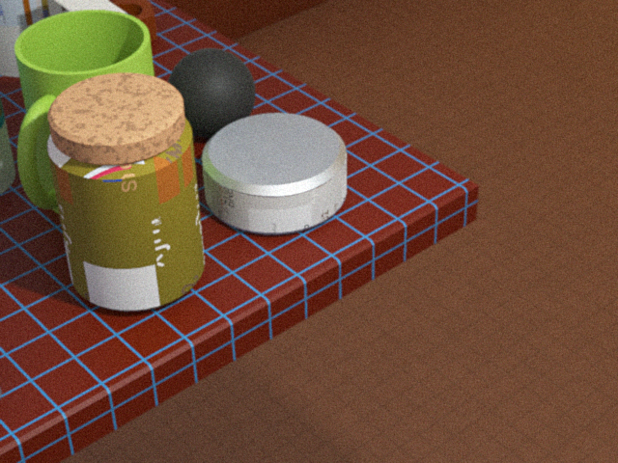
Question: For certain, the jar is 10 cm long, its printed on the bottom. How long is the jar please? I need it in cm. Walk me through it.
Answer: Actual span = 10.0 cm (from the question)
So the length is 10.0 cm.
